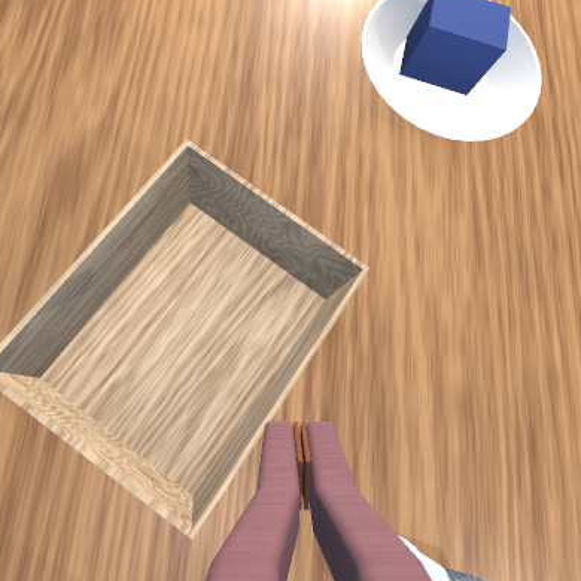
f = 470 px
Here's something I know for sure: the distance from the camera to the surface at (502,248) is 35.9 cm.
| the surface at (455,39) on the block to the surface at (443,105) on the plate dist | 5.4 cm |
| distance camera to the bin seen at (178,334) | 29.7 cm |
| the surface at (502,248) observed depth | 35.9 cm |
